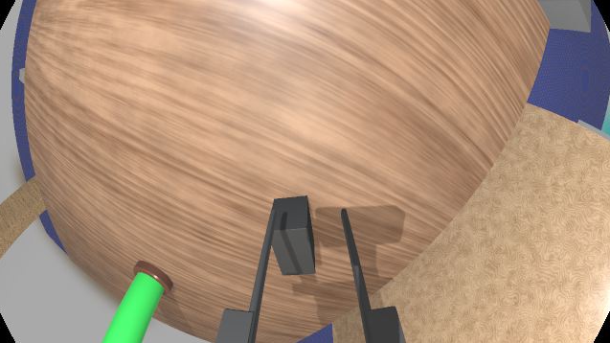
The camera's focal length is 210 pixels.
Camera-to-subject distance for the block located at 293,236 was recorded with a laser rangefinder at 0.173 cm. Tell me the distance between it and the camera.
That 0.173 cm doesn't fit this picture. I'd estimate 0.173 metres.
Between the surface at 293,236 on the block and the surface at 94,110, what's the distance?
I'd say 0.294 metres.
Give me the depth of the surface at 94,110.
It's 0.162 metres away.
